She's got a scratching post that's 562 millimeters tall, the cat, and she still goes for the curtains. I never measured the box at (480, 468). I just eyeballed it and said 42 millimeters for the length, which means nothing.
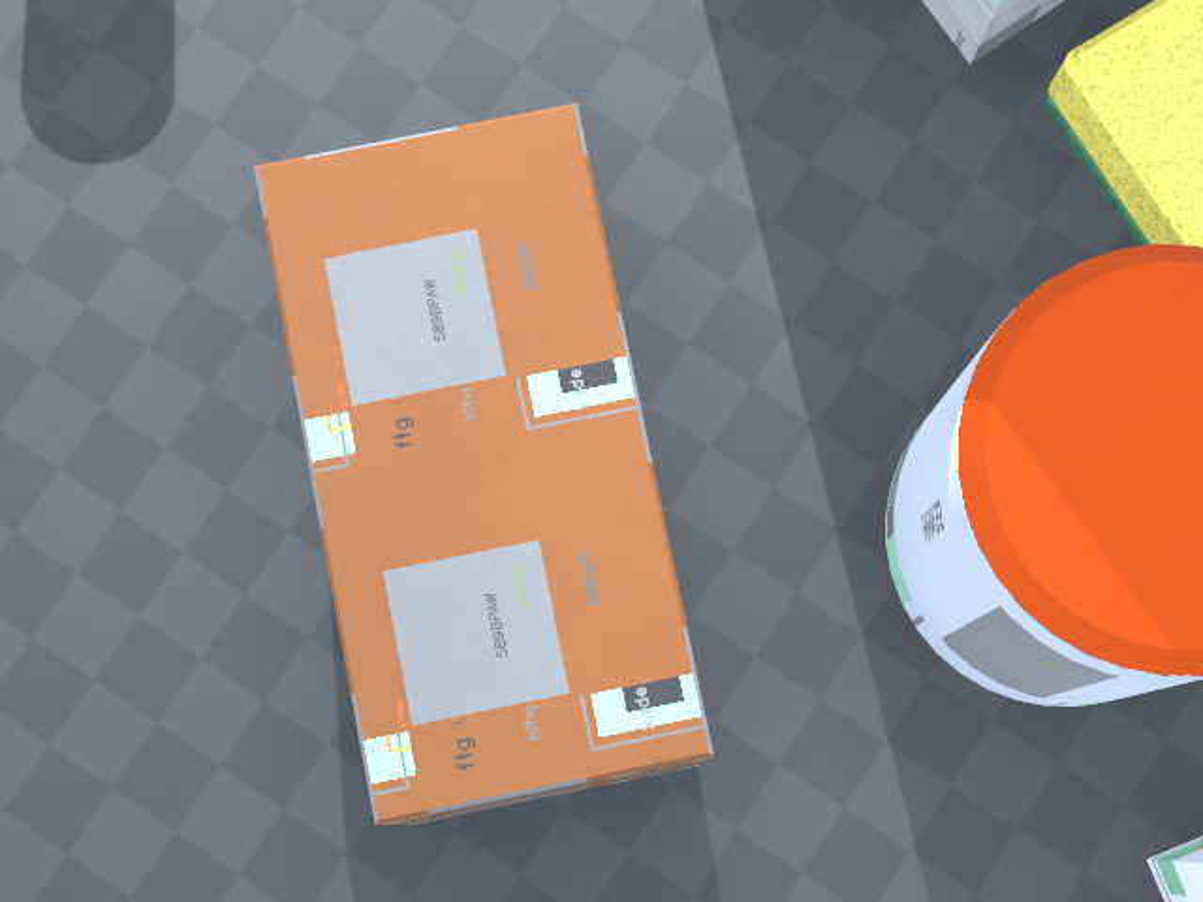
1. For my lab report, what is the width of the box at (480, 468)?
around 60 millimeters
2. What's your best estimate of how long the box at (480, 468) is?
around 123 millimeters
